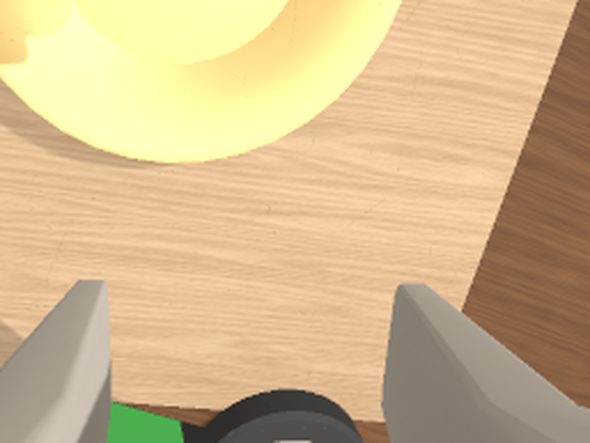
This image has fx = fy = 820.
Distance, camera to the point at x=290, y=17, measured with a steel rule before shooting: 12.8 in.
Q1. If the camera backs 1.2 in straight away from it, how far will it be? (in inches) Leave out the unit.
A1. 14

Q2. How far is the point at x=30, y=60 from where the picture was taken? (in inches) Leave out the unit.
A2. 11.7

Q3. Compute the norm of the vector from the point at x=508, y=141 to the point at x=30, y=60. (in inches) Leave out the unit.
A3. 8.3

